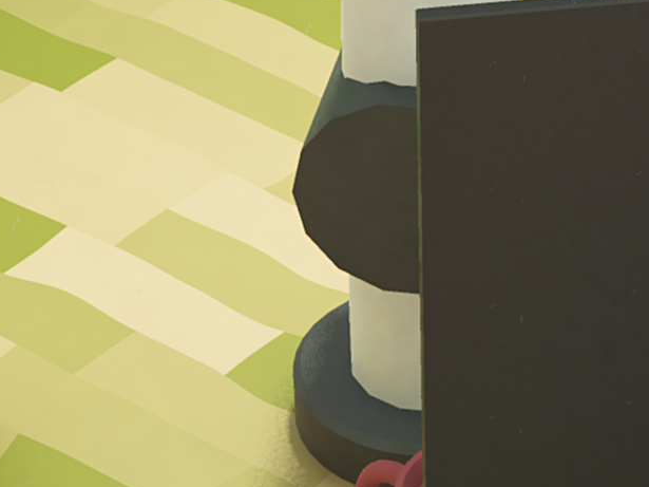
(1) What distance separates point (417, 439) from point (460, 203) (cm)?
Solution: Around 37 centimetres
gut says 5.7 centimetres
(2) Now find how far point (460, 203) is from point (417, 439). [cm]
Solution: Around 37 centimetres
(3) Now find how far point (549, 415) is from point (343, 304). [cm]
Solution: Around 38.9 centimetres
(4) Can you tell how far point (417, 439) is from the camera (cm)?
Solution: Around 136.4 centimetres
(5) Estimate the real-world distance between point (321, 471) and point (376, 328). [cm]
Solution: Around 8.4 centimetres
